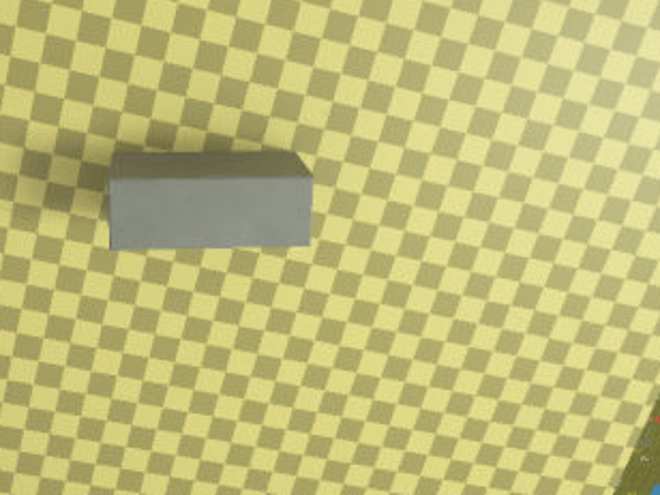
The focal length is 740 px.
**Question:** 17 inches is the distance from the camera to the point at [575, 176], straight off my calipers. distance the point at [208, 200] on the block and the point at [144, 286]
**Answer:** 3 inches

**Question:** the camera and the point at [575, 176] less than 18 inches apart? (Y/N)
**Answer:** Y

